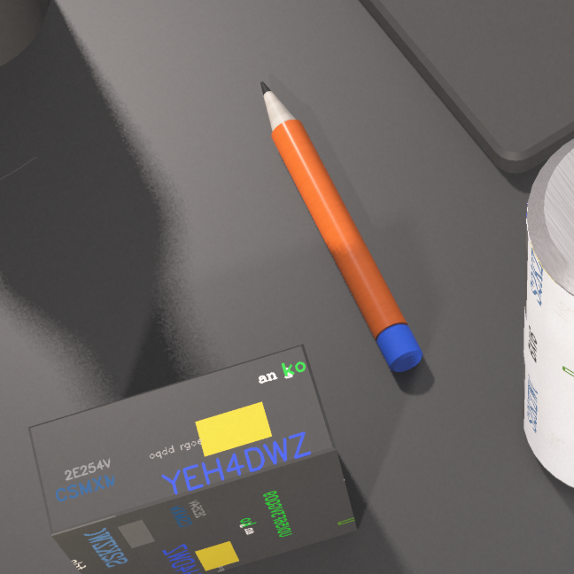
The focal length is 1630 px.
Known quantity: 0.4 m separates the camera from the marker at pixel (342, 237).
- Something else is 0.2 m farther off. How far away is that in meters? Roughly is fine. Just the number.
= 0.6
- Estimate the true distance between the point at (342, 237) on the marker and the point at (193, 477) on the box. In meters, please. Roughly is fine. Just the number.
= 0.09
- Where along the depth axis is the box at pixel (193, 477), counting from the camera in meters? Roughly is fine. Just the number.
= 0.33
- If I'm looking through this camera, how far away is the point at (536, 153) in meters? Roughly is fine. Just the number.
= 0.41
